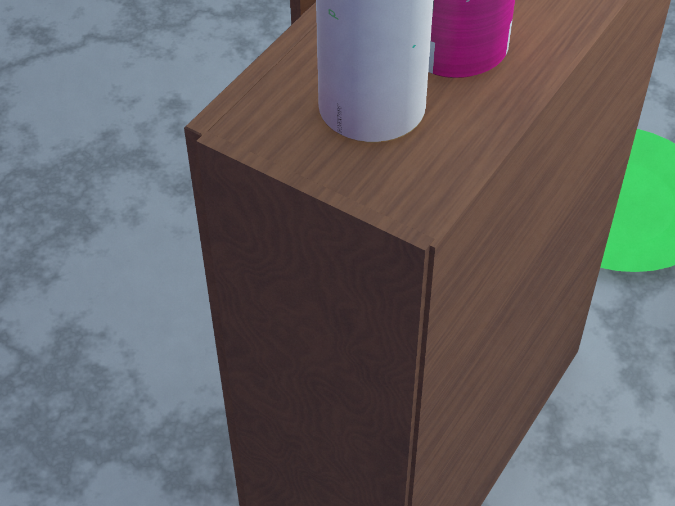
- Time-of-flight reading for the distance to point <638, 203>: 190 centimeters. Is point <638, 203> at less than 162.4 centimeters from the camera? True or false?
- false
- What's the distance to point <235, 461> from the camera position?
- 137.9 centimeters
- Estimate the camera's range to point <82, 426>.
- 164.2 centimeters
